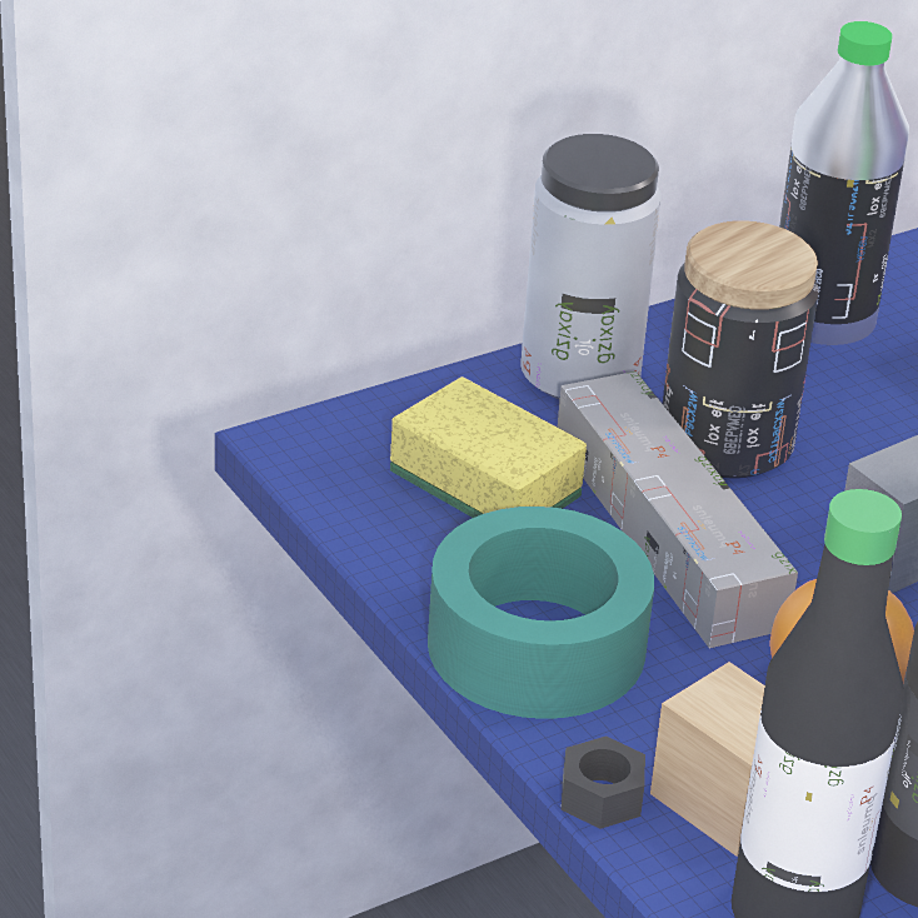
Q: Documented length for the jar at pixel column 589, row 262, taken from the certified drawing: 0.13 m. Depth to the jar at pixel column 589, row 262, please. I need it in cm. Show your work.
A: Real span = 13.0 cm (as stated)
Edge pixels: (582, 381), (602, 134)
Span in the image = √((602 - 582)² + (381 - 134)²) = 248 px
Focal length ≈ 2760 px
Distance from the camera = focal length × real span / span in the image = 2760 × 13.0 / 248 = 144.7 cm
